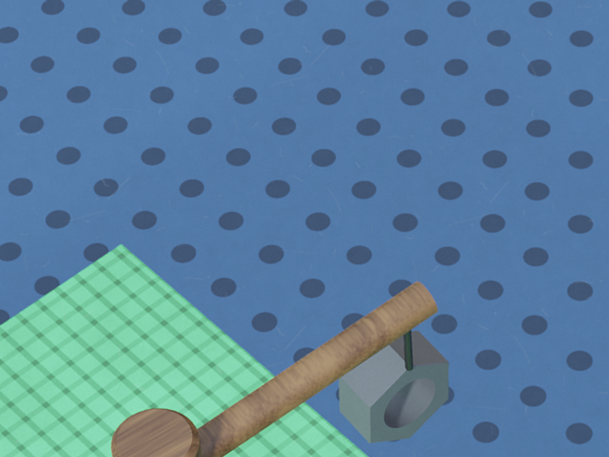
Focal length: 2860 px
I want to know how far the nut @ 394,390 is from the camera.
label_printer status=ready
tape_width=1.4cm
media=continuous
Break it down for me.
Actual span: about 3.7 cm
Edge pixels: (354, 427), (437, 350)
Span in the image = sqrt((437 - 354)^2 + (427 - 350)^2) = 113 px
Depth = focal length * actual span / span in the image = 2860 * 3.7 / 113 = 93.6 cm
